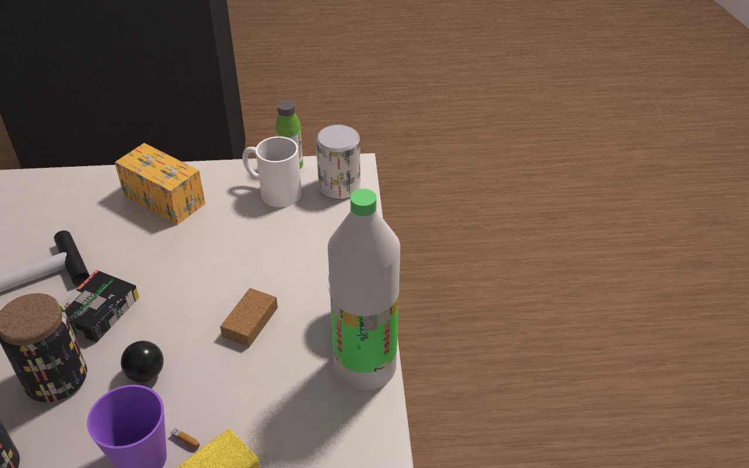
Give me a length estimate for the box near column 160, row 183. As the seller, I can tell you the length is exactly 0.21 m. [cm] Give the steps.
True size = 21.0 cm, as given
So the length is 21.0 cm.
